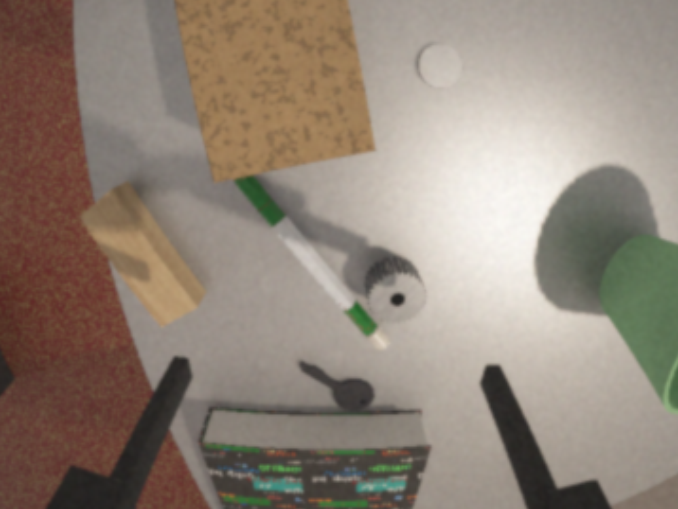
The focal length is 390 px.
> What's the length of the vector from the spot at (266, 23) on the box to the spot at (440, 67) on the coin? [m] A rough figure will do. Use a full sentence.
As the crow flies, the spot at (266, 23) on the box to the spot at (440, 67) on the coin is 0.09 metres.
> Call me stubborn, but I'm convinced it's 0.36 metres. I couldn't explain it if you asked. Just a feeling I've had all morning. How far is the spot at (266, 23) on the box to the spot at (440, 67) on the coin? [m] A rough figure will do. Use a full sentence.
Taking depth into account, the spot at (266, 23) on the box and the spot at (440, 67) on the coin are 0.09 metres apart.
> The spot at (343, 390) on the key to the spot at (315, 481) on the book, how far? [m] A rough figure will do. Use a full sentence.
The segment joining the spot at (343, 390) on the key and the spot at (315, 481) on the book has a length of 0.07 metres.
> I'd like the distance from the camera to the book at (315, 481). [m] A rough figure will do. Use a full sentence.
Along the camera's viewing axis, the book at (315, 481) is 0.22 metres out.
